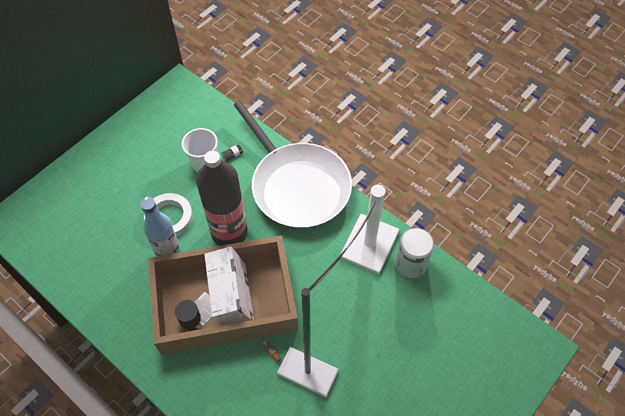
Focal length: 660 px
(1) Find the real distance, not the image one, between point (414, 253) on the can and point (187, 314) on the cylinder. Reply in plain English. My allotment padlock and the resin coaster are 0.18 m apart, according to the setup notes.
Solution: Approximately 0.5 m.
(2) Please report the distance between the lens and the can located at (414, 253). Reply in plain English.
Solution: Depth: 1.43 m.
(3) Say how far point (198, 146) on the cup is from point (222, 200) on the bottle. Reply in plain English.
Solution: About 0.33 m apart.
